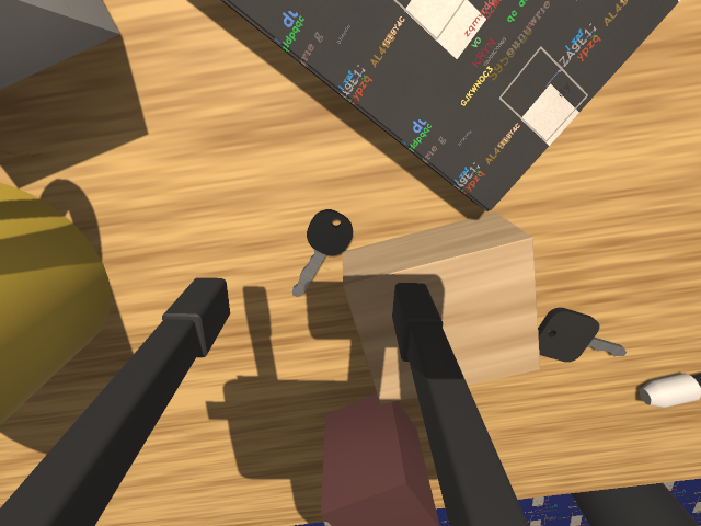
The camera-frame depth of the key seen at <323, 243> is 14.7 centimetres.
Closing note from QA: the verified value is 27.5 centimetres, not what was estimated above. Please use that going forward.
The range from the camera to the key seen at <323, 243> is 27.5 centimetres.
